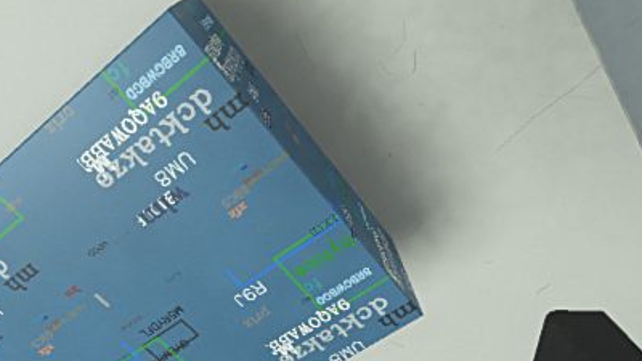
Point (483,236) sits 283 mm from the camera.
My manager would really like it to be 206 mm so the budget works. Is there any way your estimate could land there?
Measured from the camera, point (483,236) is 283 mm away.
